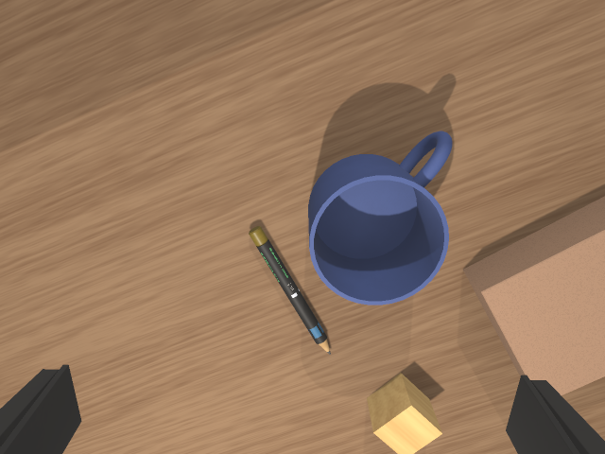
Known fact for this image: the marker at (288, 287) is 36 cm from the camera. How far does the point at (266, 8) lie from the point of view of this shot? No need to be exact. 30 cm
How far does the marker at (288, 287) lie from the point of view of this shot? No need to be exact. 36 cm
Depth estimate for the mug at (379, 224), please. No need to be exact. 35 cm
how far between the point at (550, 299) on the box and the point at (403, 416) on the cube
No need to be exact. 15 cm
